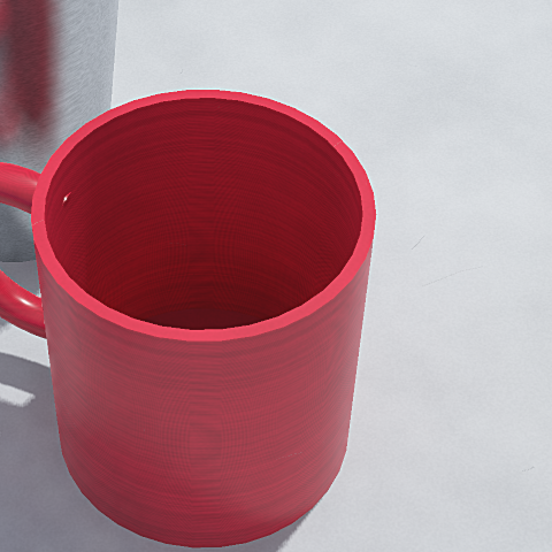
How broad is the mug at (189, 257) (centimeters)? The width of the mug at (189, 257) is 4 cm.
4 cm

